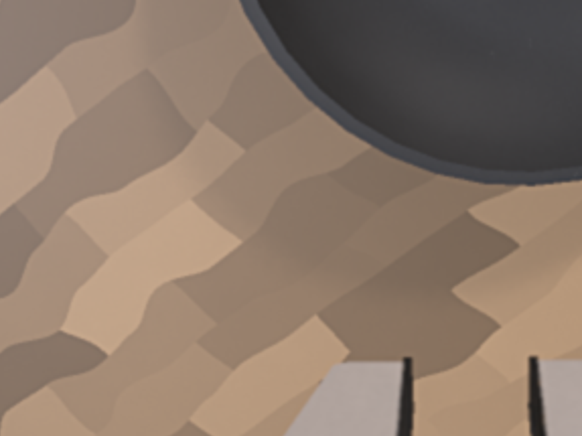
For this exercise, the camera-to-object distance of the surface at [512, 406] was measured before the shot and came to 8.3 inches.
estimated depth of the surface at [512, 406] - 8.3 inches.
